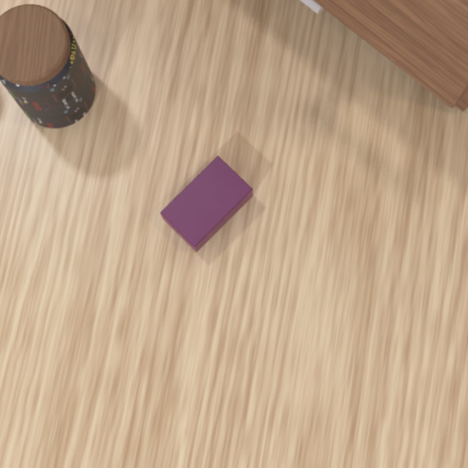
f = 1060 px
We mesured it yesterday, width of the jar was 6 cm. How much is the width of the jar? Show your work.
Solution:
Real size ≈ 6.0 cm (from the question)
There's nothing to calculate: the width is 6.0 cm.
